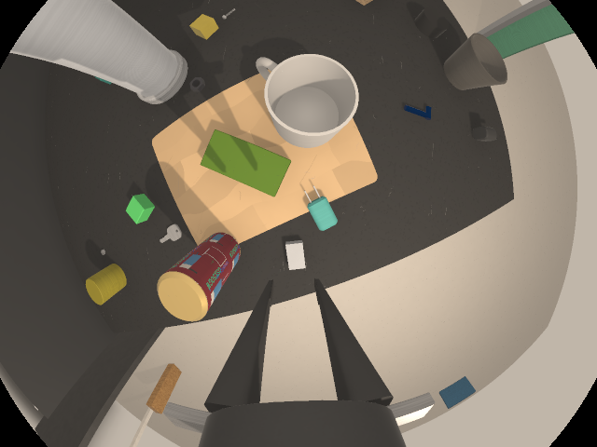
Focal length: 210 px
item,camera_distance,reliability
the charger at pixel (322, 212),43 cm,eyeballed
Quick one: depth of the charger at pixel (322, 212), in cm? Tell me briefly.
It's 25.8 cm away.
